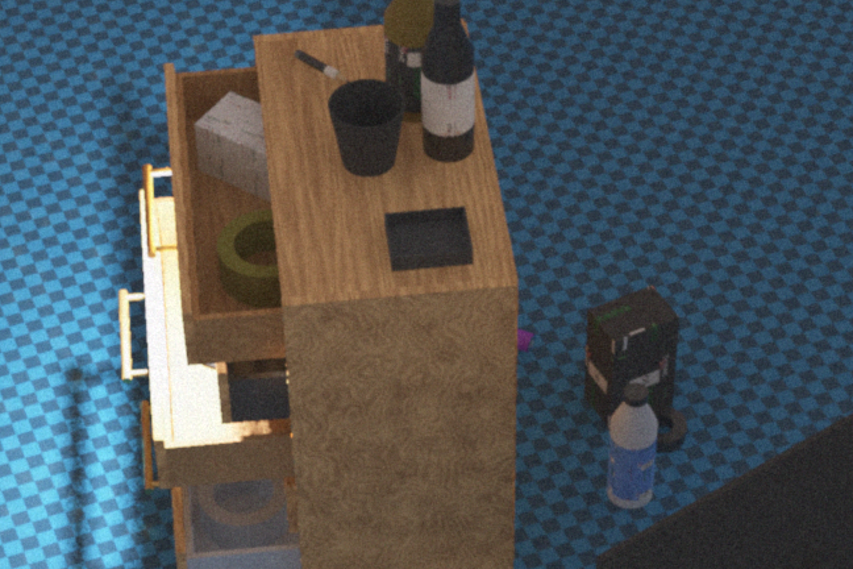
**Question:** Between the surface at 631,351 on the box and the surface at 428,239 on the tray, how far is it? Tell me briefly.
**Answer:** The distance is about 1.6 ft.

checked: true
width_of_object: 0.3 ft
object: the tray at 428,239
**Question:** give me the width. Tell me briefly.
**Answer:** 0.3 ft wide.

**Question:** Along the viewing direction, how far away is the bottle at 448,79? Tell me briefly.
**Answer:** 9.4 ft.

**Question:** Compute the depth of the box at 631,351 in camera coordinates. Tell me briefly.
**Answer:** Depth: 10.7 ft.

